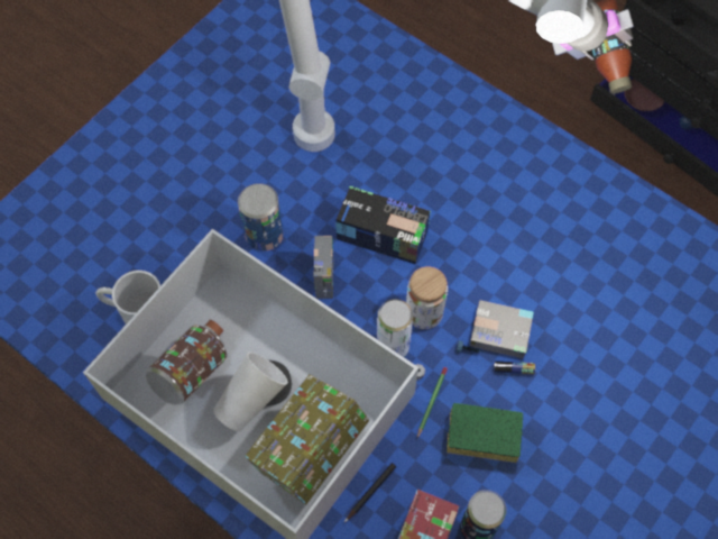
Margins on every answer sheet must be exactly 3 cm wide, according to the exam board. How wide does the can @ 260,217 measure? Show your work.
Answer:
Depth ≈ 159.0 cm
Edge pixels: (241, 221), (279, 213)
Size in pixels = sqrt((279 - 241)^2 + (221 - 213)^2) = 39 px
Focal length ≈ 980 px
True size = depth * size in pixels / focal length = 159.0 * 39 / 980 = 6.3 cm
